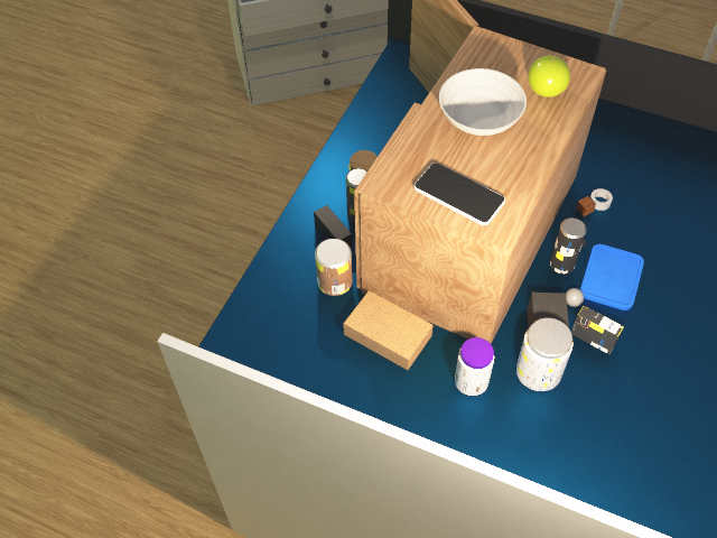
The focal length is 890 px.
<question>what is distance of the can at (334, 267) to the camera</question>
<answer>The can at (334, 267) has a depth from the camera of 1.77 m.</answer>
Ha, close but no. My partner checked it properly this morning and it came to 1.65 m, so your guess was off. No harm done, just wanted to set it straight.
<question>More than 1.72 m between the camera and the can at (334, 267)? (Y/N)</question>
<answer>N</answer>
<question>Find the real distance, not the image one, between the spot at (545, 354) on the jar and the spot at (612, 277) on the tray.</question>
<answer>Going straight from the spot at (545, 354) on the jar to the spot at (612, 277) on the tray covers 0.33 m.</answer>
